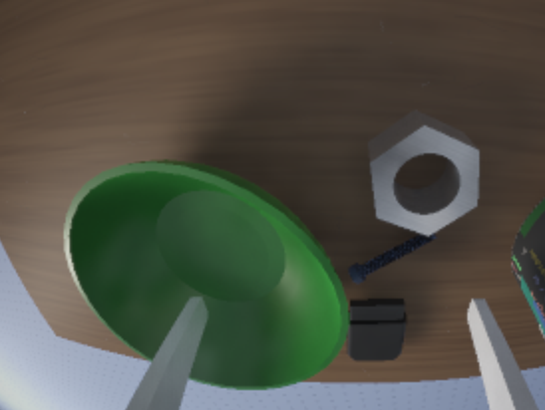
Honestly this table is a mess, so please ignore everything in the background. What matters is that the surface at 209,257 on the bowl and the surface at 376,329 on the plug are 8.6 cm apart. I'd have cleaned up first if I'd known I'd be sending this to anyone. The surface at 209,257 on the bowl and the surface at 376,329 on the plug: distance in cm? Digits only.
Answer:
8.6
